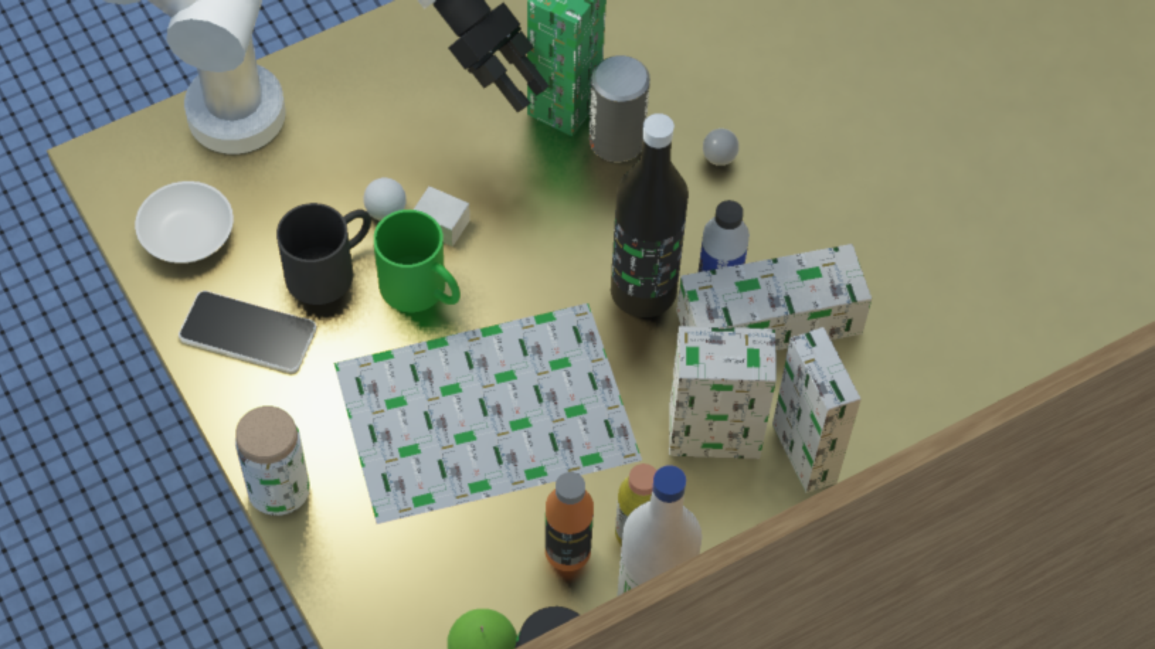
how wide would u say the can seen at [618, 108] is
I'd say 0.06 m.
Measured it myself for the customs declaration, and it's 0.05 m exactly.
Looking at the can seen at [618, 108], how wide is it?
0.05 m
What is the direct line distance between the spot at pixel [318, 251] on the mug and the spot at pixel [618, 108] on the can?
I get 0.3 m.
